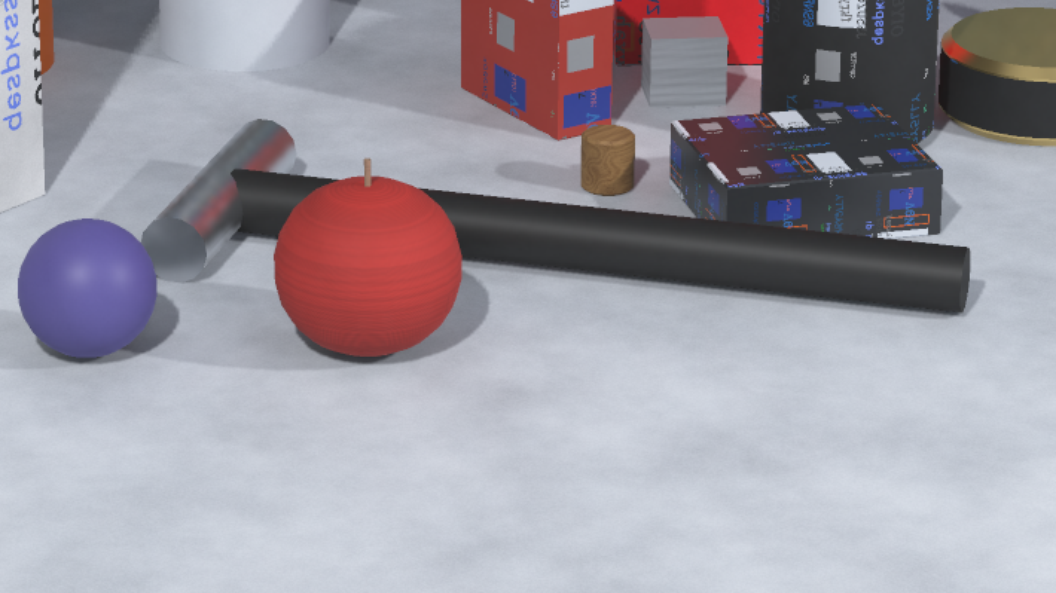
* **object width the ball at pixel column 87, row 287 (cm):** 5
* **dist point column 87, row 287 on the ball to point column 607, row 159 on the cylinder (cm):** 26
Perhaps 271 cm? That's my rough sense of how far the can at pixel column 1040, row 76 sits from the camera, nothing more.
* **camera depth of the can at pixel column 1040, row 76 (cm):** 160
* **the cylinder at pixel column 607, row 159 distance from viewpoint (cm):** 155
